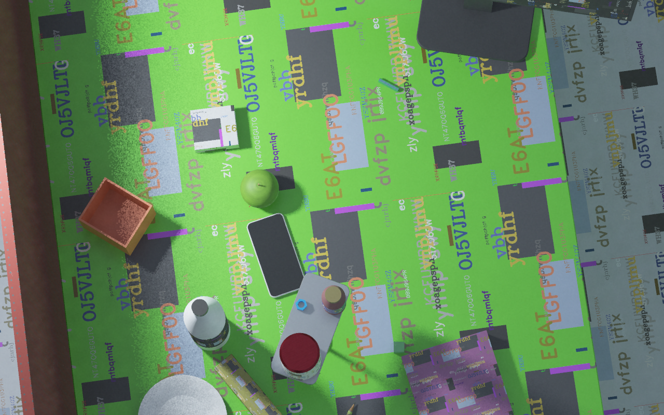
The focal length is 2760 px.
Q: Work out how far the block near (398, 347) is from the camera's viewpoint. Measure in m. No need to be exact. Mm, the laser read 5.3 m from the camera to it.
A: 5.3
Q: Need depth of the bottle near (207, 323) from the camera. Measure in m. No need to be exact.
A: 5.1
